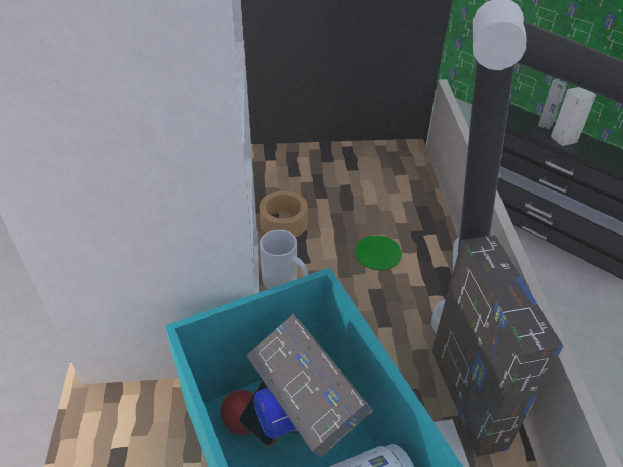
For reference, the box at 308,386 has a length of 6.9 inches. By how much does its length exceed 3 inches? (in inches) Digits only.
3.9
